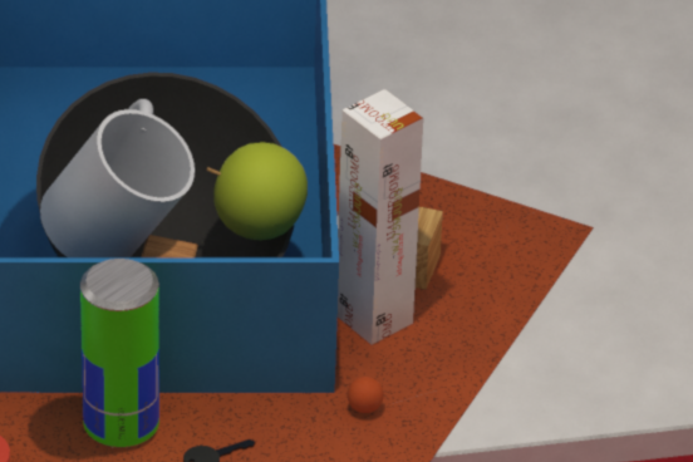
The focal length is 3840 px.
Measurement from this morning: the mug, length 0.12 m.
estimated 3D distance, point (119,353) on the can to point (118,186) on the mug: 0.12 m.
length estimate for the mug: 0.12 m.
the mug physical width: 0.08 m.
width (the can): 0.05 m.
